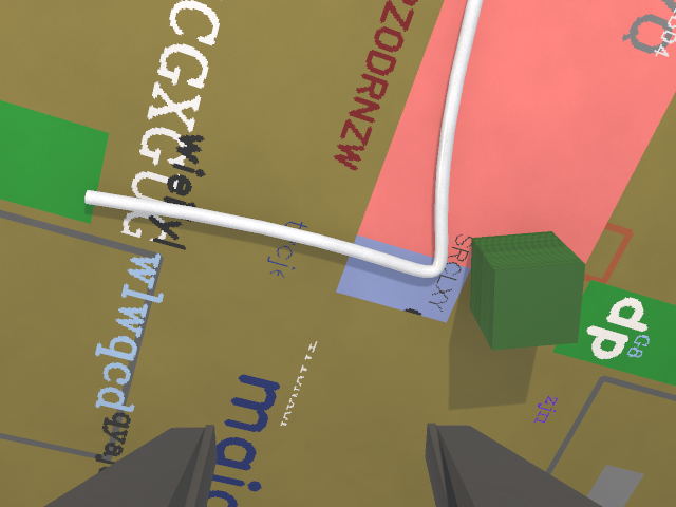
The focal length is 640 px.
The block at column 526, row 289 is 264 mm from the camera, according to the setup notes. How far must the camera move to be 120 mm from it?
Going by the figure you gave, it's 144 mm.
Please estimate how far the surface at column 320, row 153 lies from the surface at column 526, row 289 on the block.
I get 104 mm.
